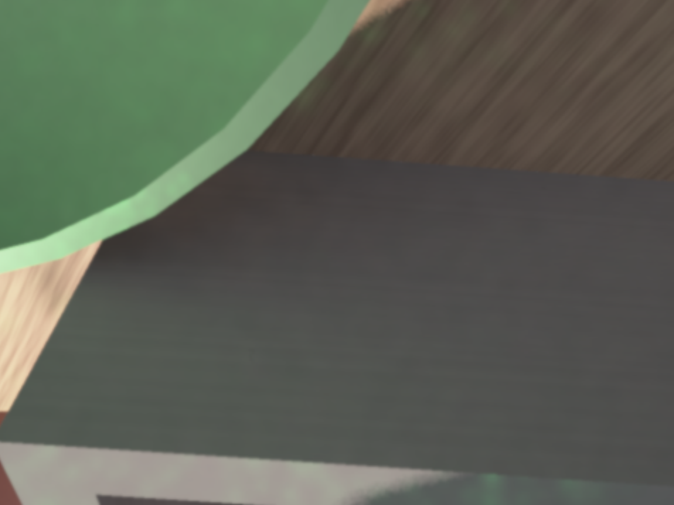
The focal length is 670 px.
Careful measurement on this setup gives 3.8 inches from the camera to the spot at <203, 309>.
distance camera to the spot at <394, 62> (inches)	4.6
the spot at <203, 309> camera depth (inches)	3.8
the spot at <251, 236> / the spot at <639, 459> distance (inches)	2.6
